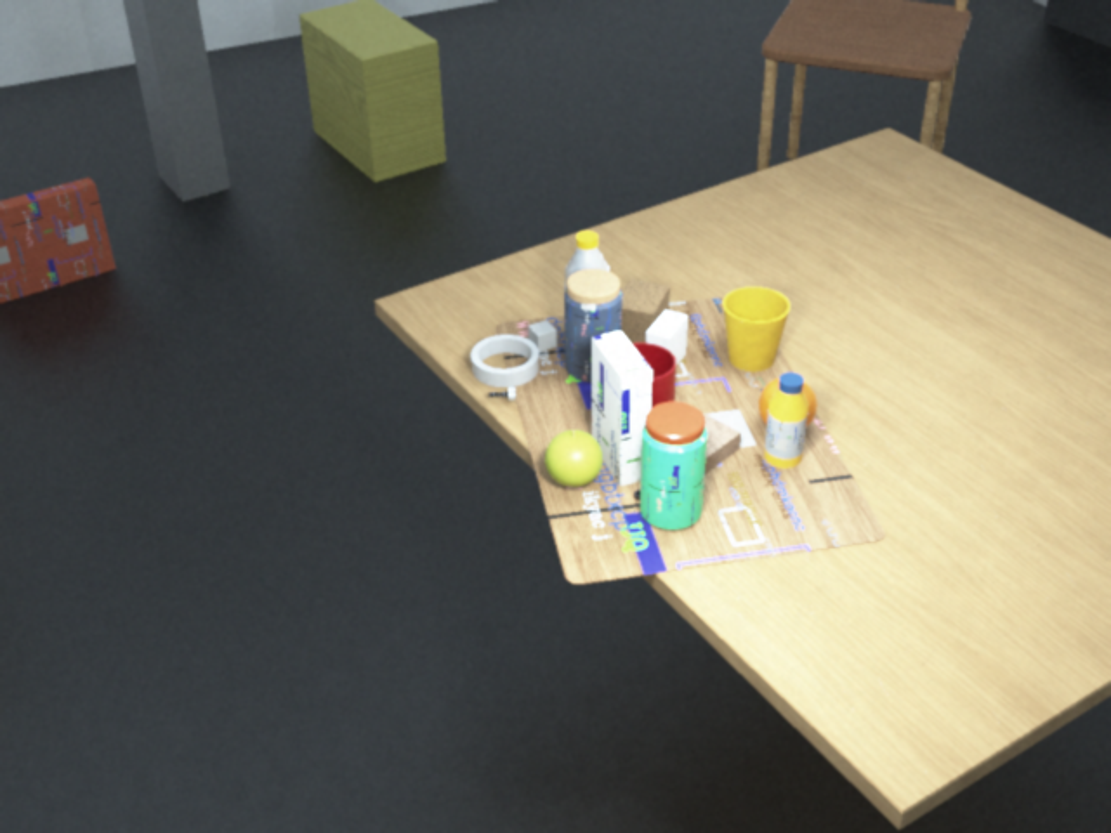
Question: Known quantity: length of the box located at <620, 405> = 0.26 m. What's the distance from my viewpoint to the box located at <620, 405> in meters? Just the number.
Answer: 2.26

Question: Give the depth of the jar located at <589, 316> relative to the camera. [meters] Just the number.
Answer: 2.51

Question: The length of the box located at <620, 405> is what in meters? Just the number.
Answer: 0.26

